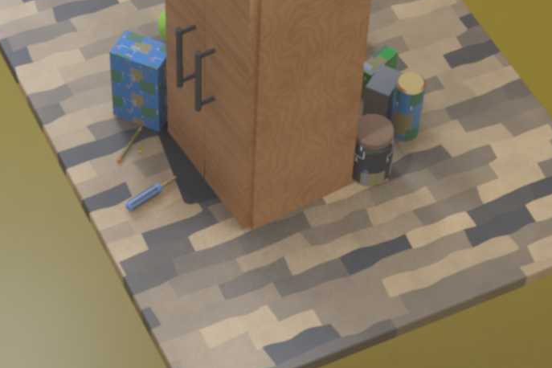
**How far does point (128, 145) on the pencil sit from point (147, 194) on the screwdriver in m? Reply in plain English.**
0.13 metres

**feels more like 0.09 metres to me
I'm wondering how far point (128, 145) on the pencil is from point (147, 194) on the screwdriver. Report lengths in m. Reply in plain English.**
I get 0.13 metres.

